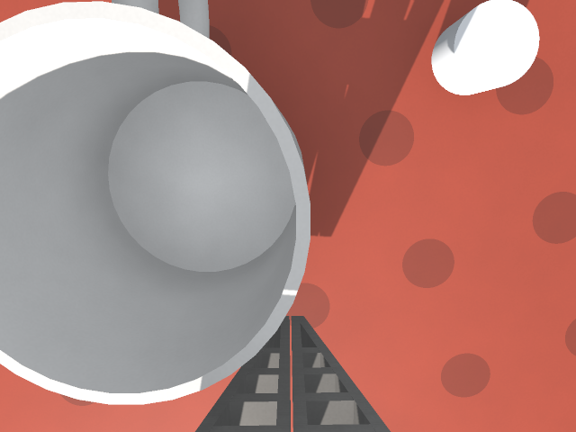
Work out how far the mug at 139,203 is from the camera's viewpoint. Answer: Somewhere near 0.17 meters.
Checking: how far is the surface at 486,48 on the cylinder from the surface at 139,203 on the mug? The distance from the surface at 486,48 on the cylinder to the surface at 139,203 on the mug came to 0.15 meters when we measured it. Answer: It comes to 0.15 meters.
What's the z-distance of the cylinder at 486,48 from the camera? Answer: 0.139 meters from the camera.
